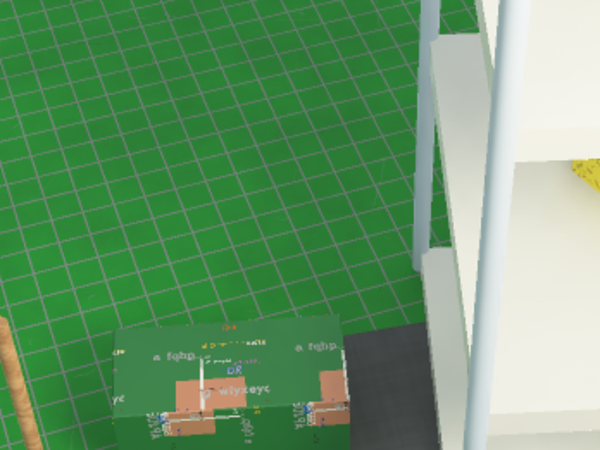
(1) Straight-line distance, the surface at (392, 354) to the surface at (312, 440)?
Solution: 115 mm
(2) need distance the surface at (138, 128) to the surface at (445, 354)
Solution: 319 mm
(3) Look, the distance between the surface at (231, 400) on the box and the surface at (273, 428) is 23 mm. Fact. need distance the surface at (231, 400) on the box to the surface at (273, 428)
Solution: 23 mm
